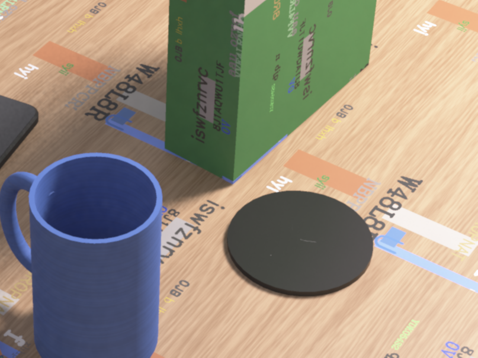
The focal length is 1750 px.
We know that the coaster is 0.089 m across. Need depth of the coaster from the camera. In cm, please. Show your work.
Real span = 8.9 cm, as given
Endpoints: (227, 243), (372, 243)
Span in the image = 372 - 227 = 145 px
Distance = focal length * real span / span in the image = 1750 * 8.9 / 145 = 107.4 cm
